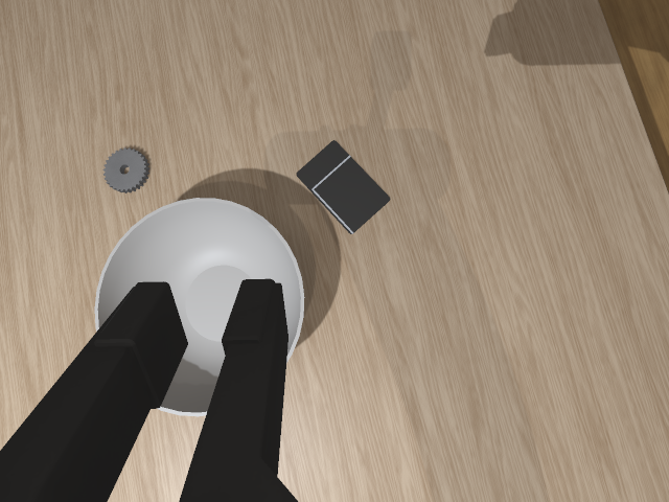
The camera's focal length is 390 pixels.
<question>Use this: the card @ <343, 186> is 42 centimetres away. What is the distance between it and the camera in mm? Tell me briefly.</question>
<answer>Based on your figure, 420mm.</answer>
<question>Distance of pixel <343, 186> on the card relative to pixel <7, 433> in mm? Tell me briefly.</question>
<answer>It comes to 447mm.</answer>
